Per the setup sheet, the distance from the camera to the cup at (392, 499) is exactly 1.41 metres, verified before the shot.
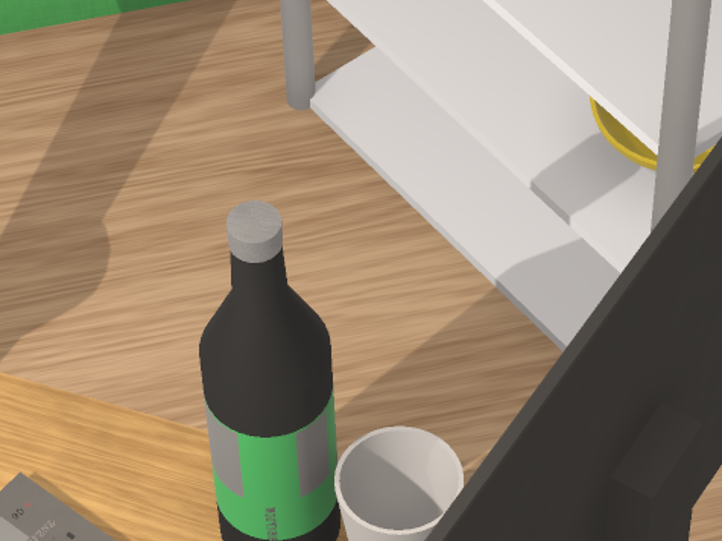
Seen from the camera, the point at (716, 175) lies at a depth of 1.12 metres.
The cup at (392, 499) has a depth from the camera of 1.41 metres.
